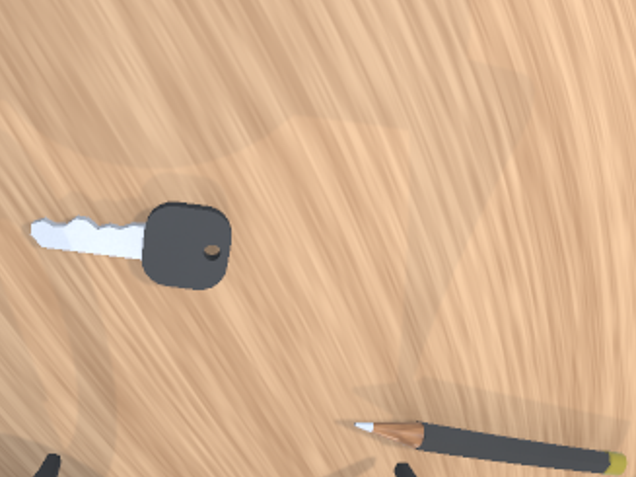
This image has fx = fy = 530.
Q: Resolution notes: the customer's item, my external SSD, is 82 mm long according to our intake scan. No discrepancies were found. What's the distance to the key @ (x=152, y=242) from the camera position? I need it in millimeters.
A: 118
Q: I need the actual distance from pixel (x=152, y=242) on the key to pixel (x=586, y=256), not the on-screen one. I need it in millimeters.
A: 122
